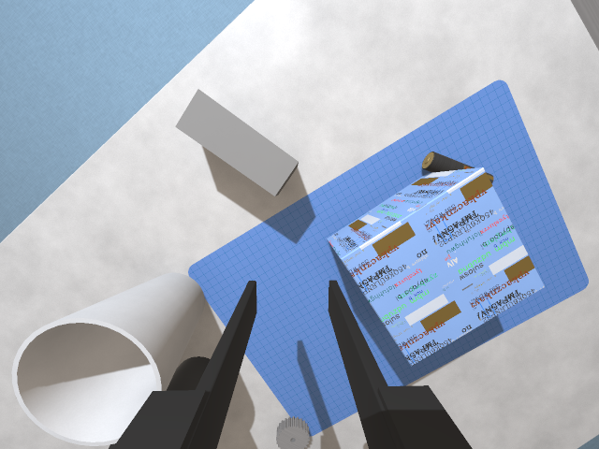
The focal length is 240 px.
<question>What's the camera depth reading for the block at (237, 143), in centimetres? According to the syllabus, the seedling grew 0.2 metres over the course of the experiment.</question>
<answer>18.9</answer>
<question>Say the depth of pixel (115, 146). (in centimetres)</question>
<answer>23.3</answer>
